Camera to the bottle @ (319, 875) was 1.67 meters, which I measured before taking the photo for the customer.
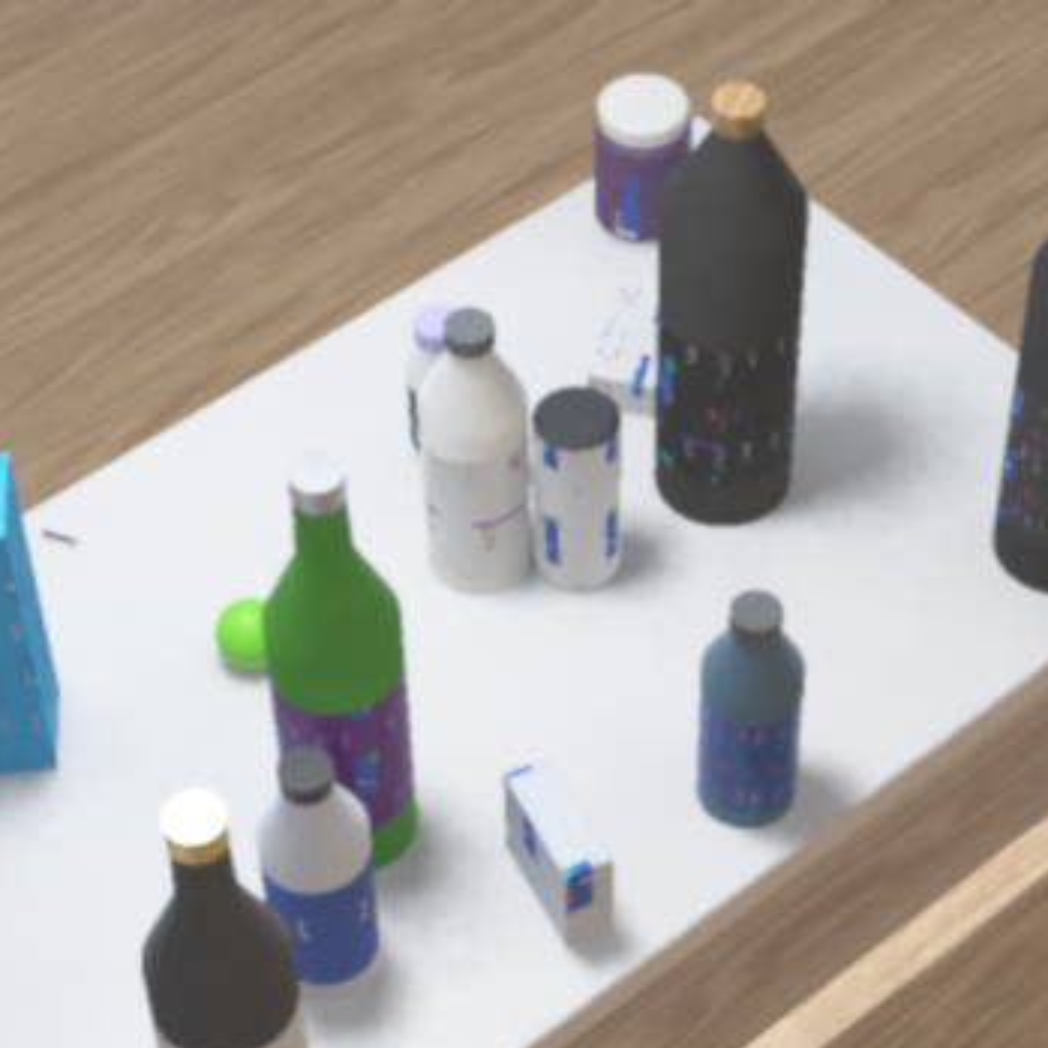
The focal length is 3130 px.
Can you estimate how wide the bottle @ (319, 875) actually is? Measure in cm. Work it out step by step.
Distance: about 167.0 cm (from the question)
Opposite edges: (261, 879), (371, 866)
Size in pixels = sqrt((371 - 261)^2 + (879 - 866)^2) = 111 px
Physical size = distance * size in pixels / focal length = 167.0 * 111 / 3130 = 5.9 cm
